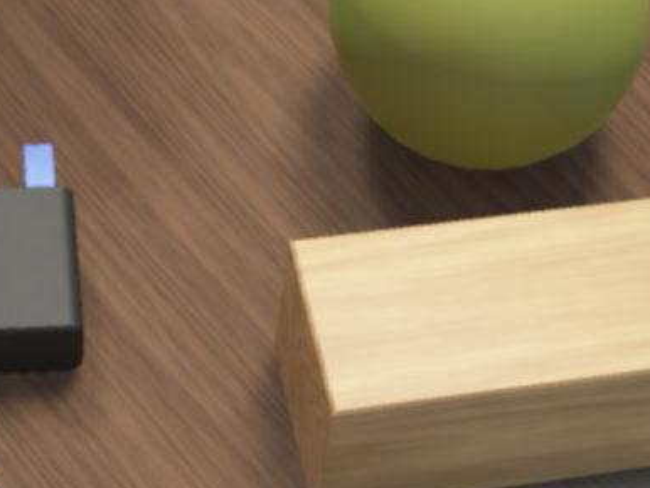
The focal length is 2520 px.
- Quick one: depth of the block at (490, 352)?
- 53.2 cm
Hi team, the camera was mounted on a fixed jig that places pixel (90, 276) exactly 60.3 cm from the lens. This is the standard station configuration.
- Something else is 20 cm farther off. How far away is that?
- 80.3 cm
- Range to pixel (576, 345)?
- 55.1 cm
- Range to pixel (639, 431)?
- 57.1 cm
